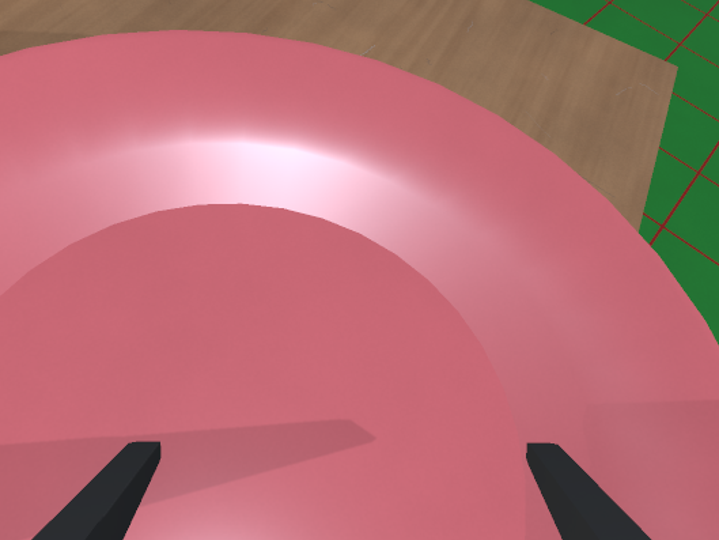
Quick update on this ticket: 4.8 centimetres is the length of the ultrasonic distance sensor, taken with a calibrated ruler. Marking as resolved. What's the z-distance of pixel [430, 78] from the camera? 23.5 centimetres
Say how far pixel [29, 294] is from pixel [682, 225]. 20.2 centimetres
